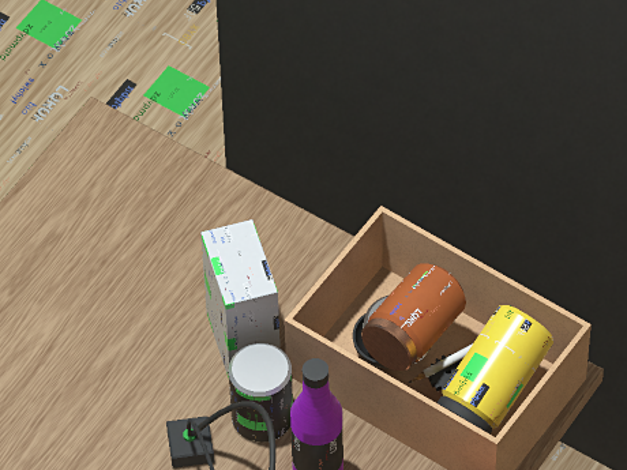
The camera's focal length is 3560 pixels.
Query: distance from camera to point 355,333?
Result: 14 feet
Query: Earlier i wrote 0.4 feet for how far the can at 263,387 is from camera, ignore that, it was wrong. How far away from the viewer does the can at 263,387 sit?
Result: 13.6 feet
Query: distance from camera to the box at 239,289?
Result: 13.6 feet
